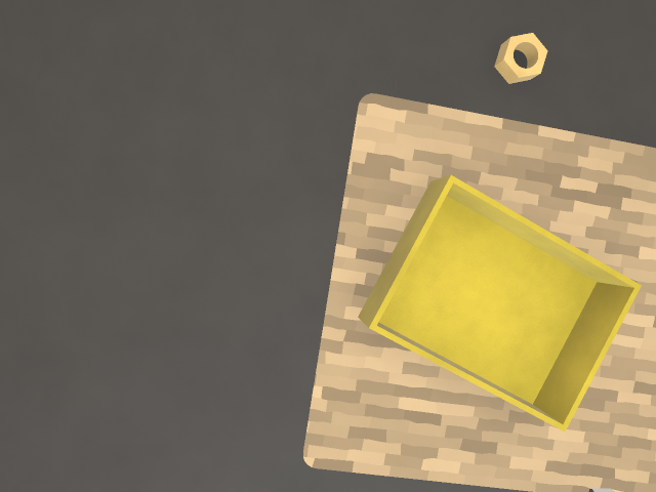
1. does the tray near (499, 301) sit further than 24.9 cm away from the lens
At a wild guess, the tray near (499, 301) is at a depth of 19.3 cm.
Yes
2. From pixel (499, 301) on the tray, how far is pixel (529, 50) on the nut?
20.3 cm
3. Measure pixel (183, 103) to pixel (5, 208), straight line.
15.2 cm
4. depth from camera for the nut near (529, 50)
40.1 cm
